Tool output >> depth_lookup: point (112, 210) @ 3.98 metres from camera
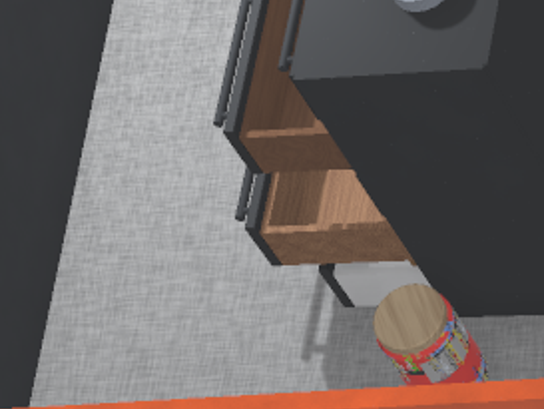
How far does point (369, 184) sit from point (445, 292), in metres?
0.22 metres

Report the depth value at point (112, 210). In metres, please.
3.98 metres

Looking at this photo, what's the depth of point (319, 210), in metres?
3.73 metres

